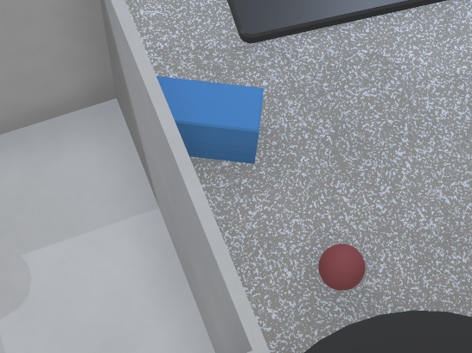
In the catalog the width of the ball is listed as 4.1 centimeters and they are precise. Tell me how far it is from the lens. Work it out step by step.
True span ≈ 4.1 cm (given)
Edge pixels: (318, 267), (365, 267)
Apparent span = 365 - 318 = 47 px
Focal length ≈ 880 px
Depth = focal length · true span / apparent span = 880 · 4.1 / 47 = 76.8 cm
